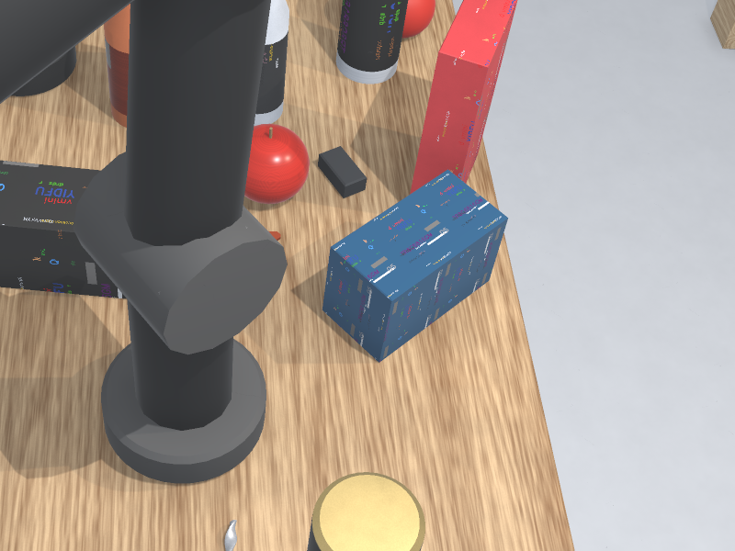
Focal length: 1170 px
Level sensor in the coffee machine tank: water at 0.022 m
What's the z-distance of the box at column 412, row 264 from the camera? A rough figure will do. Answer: ~0.85 m
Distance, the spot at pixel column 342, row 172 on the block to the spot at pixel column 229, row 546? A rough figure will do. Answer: ~0.35 m
